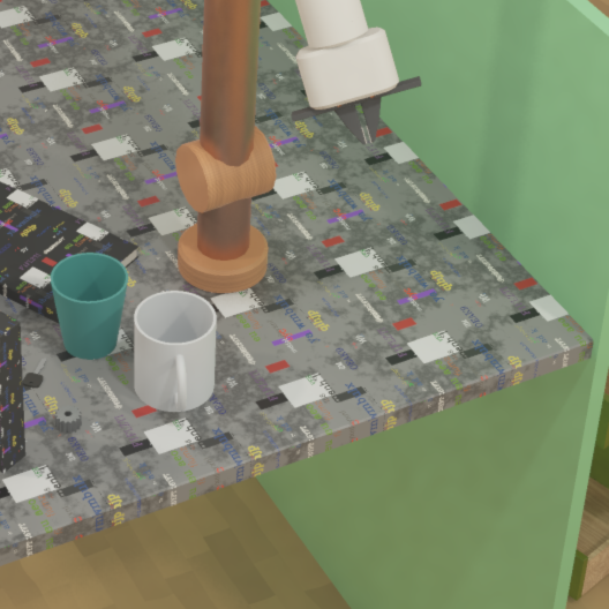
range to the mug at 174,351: 2.38 m
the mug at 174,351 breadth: 0.09 m
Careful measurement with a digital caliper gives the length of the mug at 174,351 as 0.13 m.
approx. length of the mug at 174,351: 0.13 m
